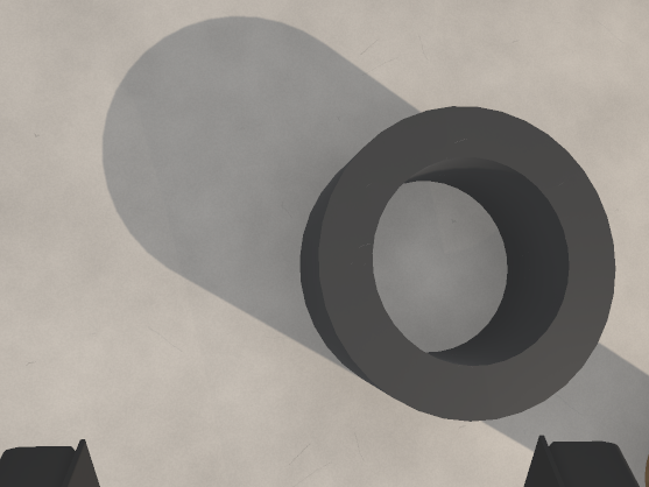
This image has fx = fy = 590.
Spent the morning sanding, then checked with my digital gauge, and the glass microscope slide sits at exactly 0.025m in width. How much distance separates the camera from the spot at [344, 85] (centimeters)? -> Looks like 26.1 centimetres.
